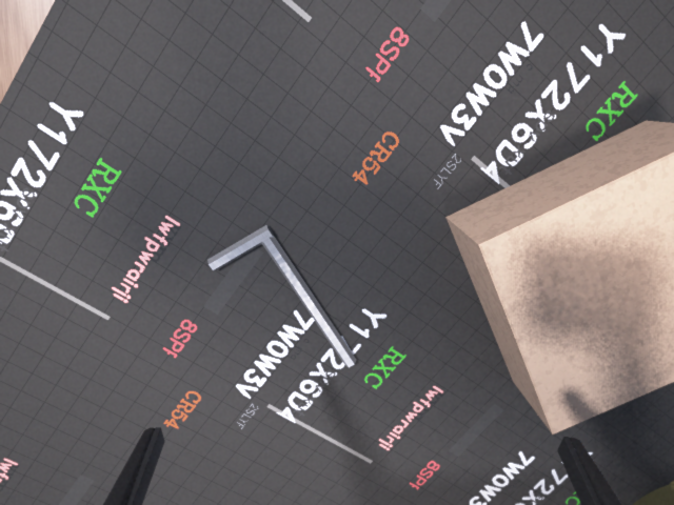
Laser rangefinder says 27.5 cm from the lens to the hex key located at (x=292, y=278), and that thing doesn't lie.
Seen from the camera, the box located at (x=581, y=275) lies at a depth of 23.8 cm.
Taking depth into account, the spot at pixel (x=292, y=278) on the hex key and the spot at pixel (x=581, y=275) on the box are 15.9 cm apart.
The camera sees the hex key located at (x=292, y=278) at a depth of 27.5 cm.
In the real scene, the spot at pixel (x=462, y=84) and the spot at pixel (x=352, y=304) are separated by 14.6 cm, point to point.
